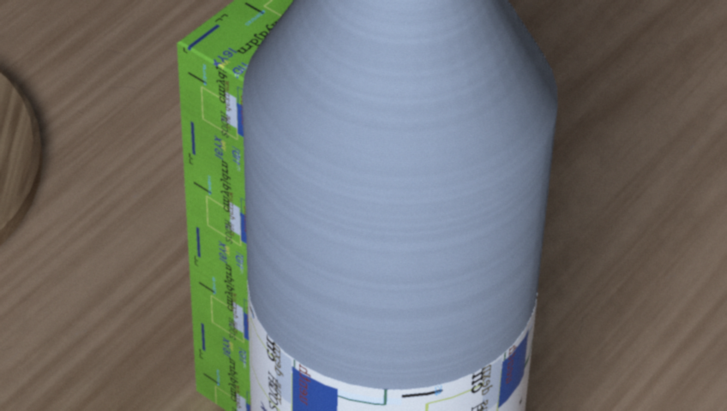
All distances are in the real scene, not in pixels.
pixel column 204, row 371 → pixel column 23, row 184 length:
12.6cm
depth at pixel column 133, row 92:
96.5cm
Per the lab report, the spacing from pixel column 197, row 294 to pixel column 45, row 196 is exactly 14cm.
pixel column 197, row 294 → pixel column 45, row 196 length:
14cm
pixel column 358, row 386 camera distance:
66cm
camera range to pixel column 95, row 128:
96cm
